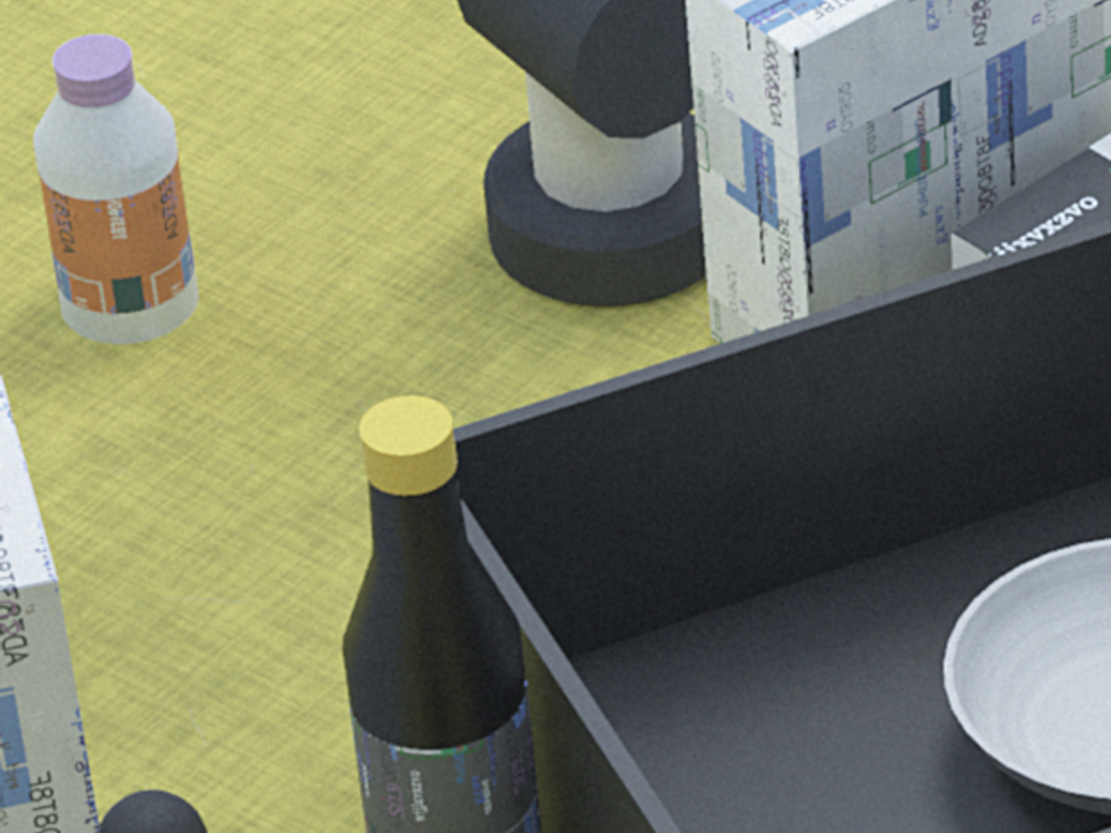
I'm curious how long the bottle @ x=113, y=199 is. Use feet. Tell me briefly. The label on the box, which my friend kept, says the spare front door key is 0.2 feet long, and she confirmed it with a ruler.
The longest visible dimension of the bottle @ x=113, y=199 is 0.4 feet.
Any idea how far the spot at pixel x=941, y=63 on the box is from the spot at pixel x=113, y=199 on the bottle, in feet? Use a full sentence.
Going straight from the spot at pixel x=941, y=63 on the box to the spot at pixel x=113, y=199 on the bottle covers 1.1 feet.
